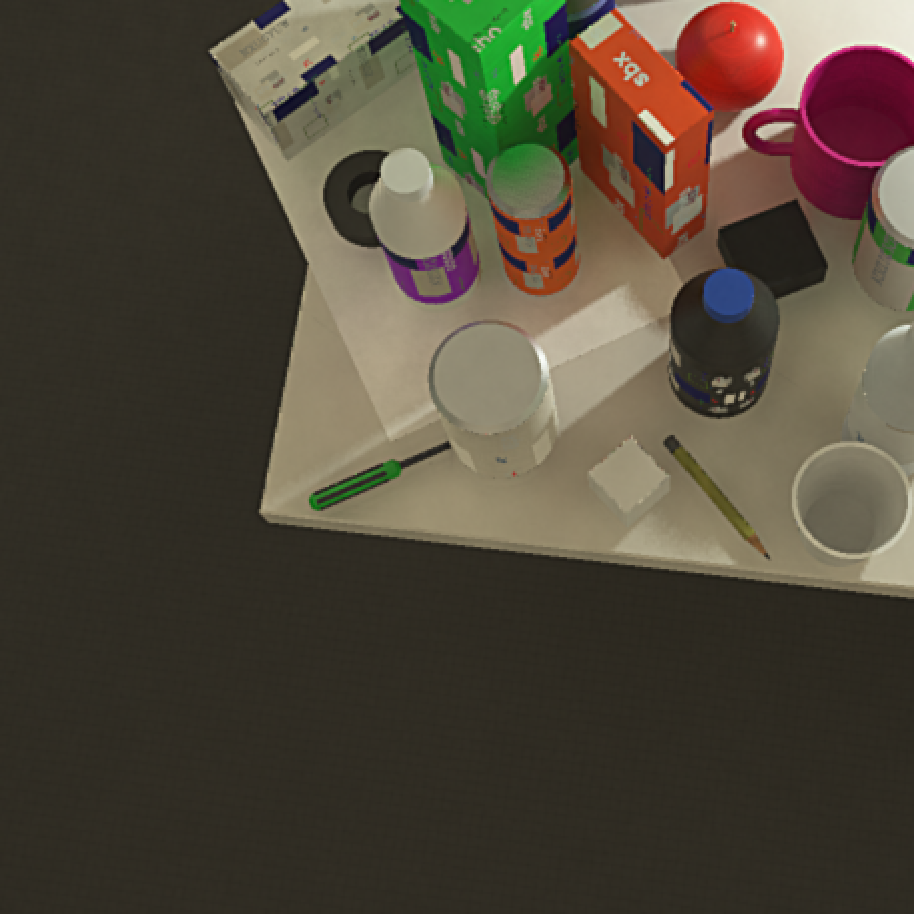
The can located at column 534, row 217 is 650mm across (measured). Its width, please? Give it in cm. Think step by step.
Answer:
650mm can't be right, so I'll go by the picture.
Distance: about 99.2 cm
Edges: (495, 223), (574, 212)
Size in pixels = sqrt((574 - 495)^2 + (223 - 212)^2) = 80 px
Focal length: about 1580 px
Real size = distance * size in pixels / focal length = 99.2 * 80 / 1580 = 5.0 cm
